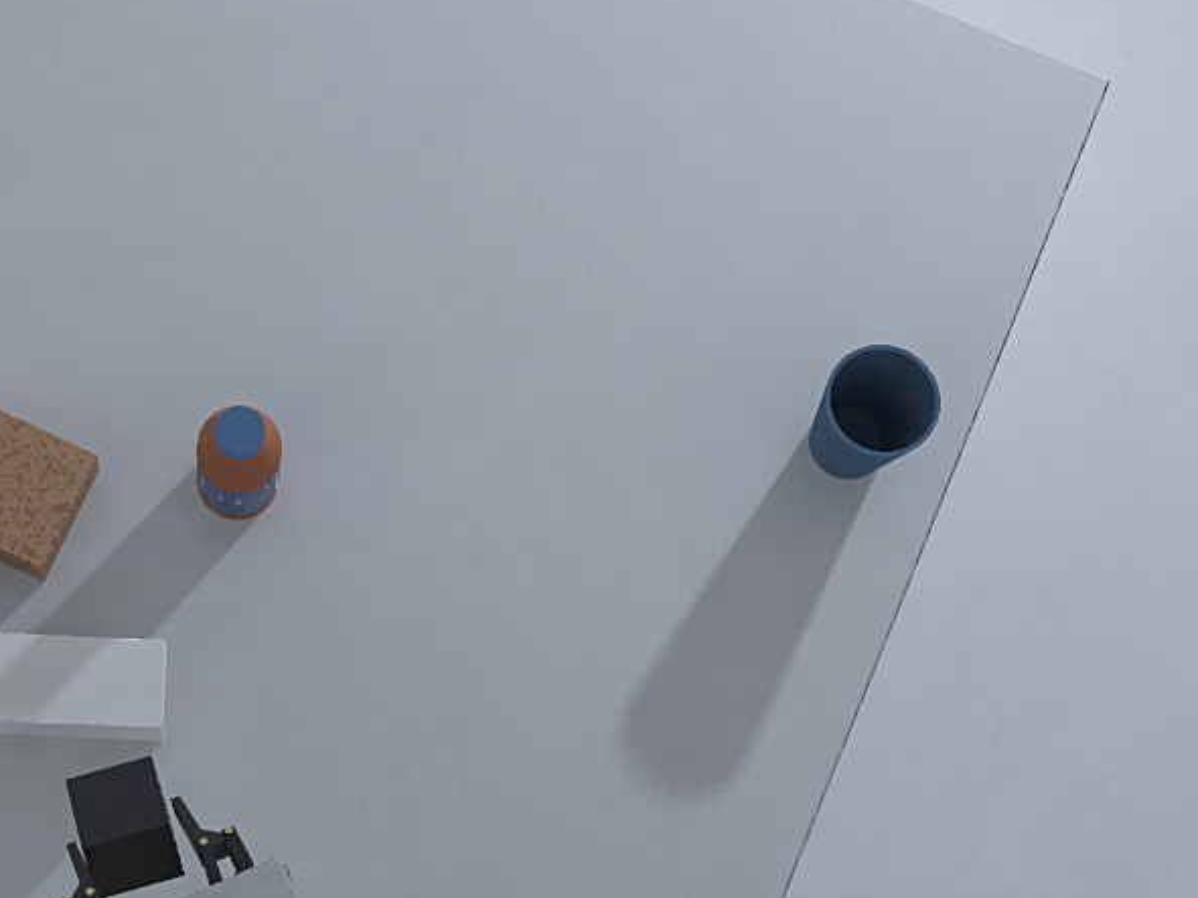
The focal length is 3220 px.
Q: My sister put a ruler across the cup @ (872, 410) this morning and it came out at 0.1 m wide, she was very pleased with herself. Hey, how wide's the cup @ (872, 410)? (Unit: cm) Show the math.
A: Real span ~ 10.0 cm (from the question)
So the width is 10.0 cm.
